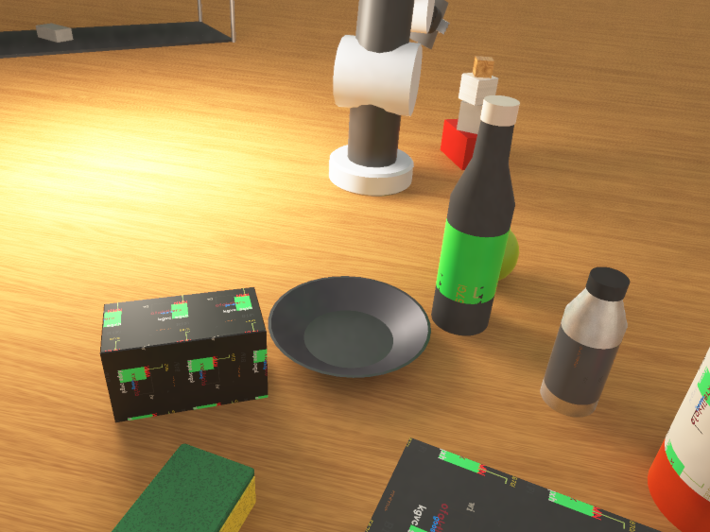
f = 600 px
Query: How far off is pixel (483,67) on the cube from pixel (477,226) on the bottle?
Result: About 463 millimeters.
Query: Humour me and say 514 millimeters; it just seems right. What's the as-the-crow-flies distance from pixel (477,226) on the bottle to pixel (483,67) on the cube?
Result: About 463 millimeters.
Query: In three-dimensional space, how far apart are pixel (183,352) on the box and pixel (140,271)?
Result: About 236 millimeters.
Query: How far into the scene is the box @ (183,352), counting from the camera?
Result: About 464 millimeters.
